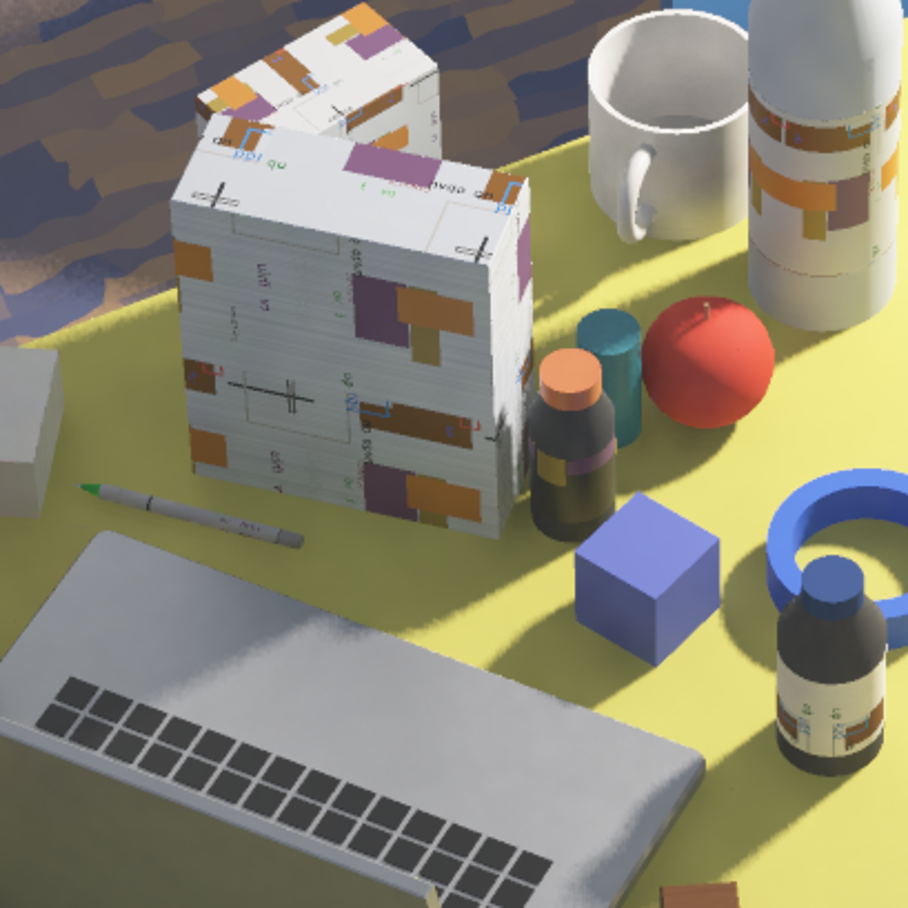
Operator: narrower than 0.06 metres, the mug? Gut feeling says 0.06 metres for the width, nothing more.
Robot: no
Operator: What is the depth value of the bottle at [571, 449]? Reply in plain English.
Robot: Its depth is about 3.36 metres.
